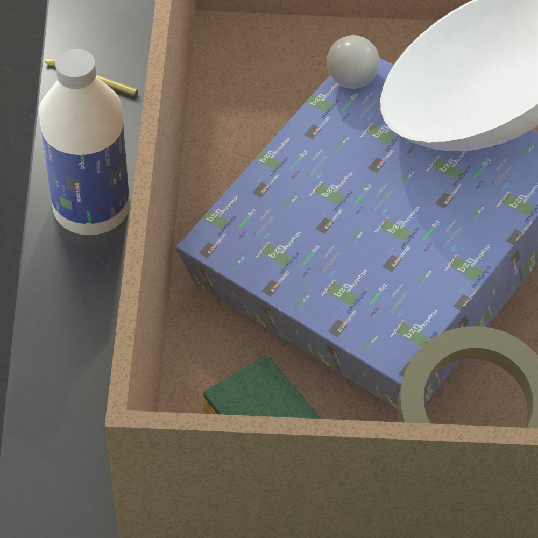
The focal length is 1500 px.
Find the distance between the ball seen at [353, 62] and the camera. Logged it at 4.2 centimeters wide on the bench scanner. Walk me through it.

Actual span ≈ 4.2 cm, as given
Endpoints: (326, 62), (379, 62)
Apparent span = 379 − 326 = 53 px
Distance from the camera = focal length × actual span ÷ apparent span = 1500 × 4.2 ÷ 53 = 118.9 cm
